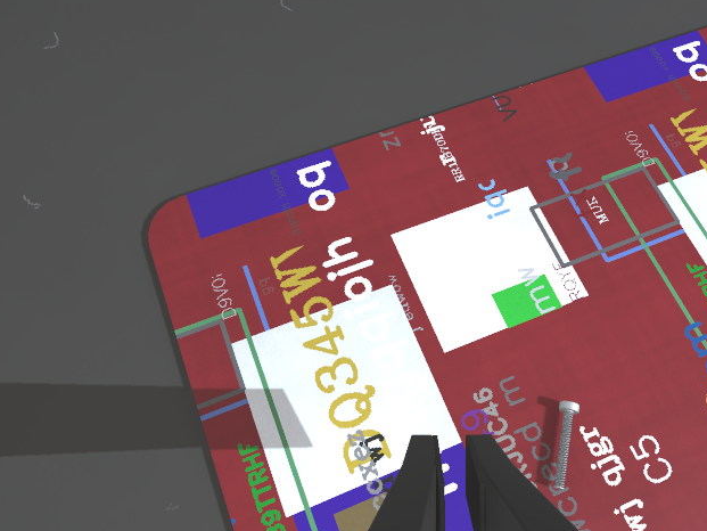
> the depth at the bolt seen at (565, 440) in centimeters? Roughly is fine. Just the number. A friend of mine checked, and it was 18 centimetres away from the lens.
18
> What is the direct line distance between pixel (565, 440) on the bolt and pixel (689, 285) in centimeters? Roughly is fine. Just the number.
7
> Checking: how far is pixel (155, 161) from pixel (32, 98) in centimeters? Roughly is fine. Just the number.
5
